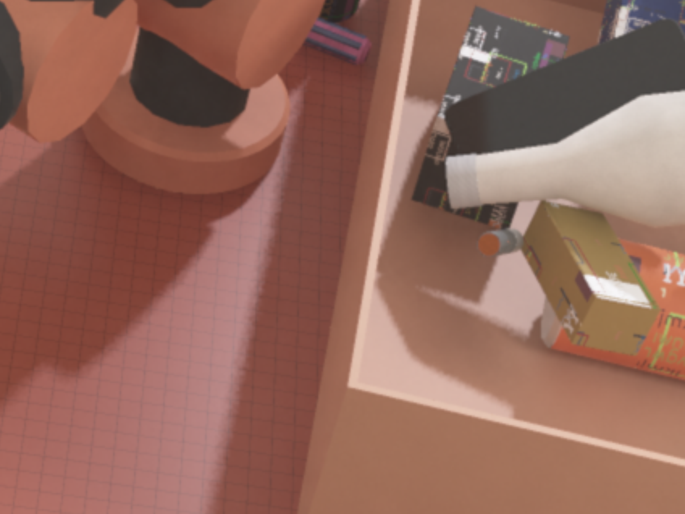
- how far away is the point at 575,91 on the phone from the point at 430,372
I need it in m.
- About 0.2 meters apart.
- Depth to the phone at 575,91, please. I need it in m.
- About 1.42 meters.
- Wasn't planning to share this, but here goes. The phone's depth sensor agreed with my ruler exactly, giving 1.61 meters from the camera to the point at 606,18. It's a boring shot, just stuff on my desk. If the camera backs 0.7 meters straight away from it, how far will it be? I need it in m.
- That comes to 2.31 meters.
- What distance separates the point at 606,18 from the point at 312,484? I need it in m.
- It comes to 0.52 meters.
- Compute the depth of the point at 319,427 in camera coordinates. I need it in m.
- It's 1.28 meters away.
